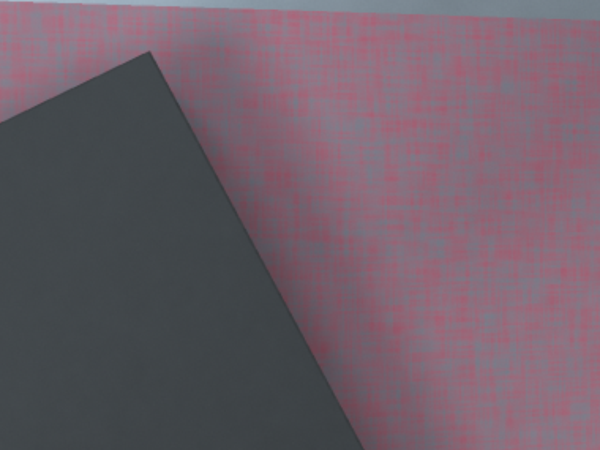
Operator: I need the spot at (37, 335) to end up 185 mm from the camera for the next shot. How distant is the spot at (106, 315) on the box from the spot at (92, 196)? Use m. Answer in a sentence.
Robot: The Euclidean distance from the spot at (106, 315) on the box to the spot at (92, 196) measures 0.036 m.
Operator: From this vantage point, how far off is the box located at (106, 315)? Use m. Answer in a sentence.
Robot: The distance from the camera to the box located at (106, 315) is 0.238 m.
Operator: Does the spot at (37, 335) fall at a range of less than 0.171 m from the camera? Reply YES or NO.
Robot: NO
